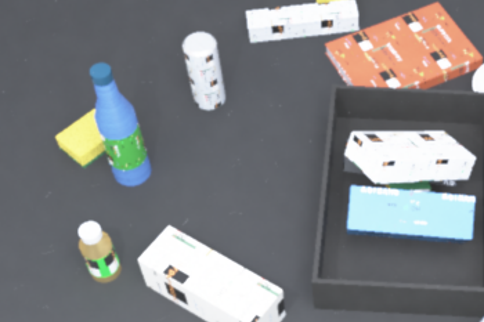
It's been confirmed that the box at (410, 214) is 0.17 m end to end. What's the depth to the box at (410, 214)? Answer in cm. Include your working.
Physical size = 17.0 cm (given)
Opposite edges: (348, 209), (472, 220)
Size in pixels = √((472 - 348)² + (220 - 209)²) = 124 px
Focal length ≈ 970 px
Distance = focal length · physical size / size in pixels = 970 · 17.0 / 124 = 133.0 cm
